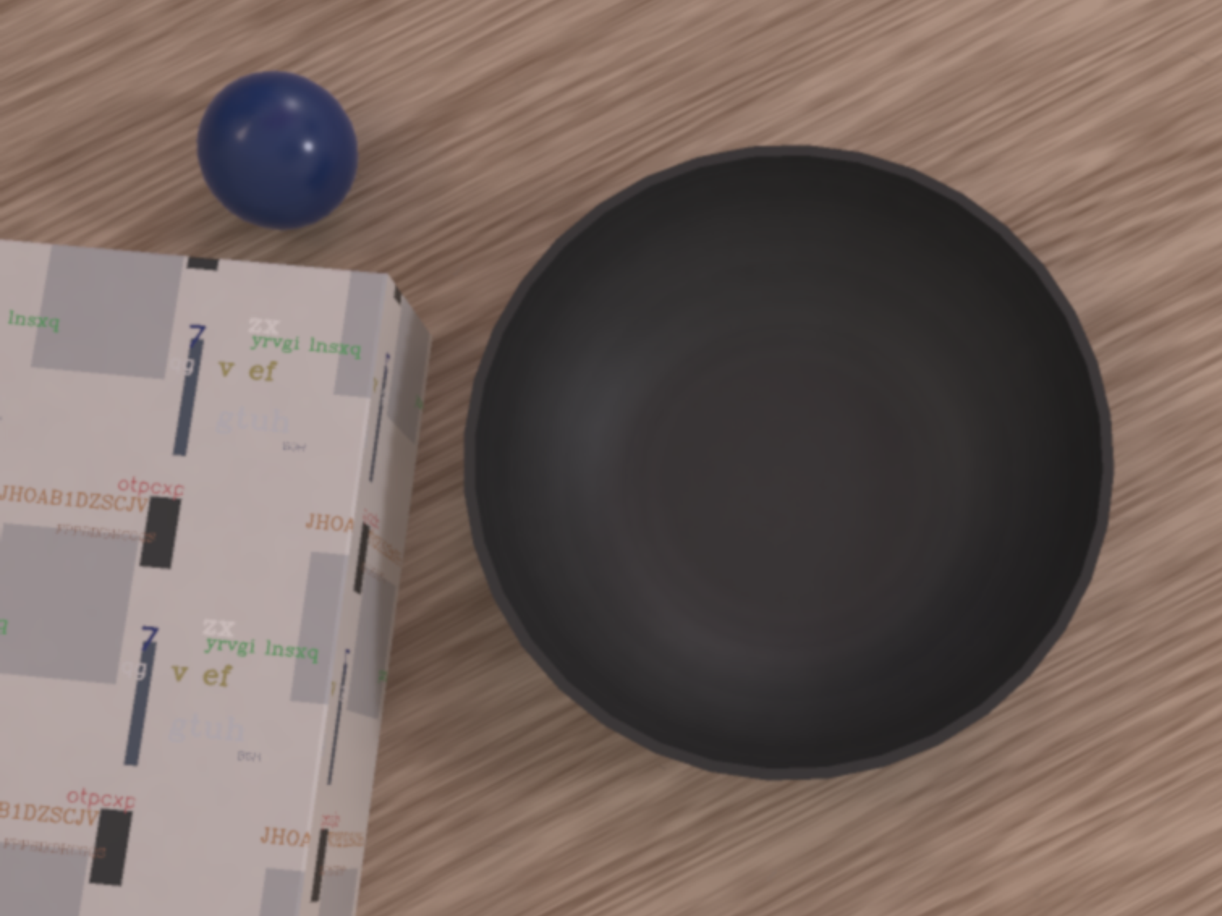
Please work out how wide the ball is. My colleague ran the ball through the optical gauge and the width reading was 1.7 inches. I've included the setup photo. 1.7 inches
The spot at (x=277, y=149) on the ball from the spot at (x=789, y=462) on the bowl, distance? 6.6 inches
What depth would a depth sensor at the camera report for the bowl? 19.8 inches
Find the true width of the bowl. 6.8 inches
